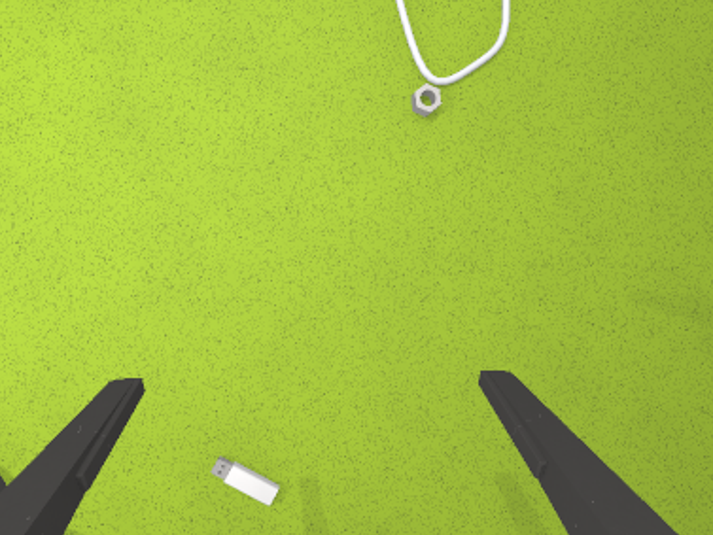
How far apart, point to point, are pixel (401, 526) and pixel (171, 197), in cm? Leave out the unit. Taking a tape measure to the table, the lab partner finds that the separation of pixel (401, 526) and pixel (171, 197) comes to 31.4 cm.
31.4

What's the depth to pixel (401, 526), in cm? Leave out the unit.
31.1

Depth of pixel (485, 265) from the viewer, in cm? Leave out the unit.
31.2

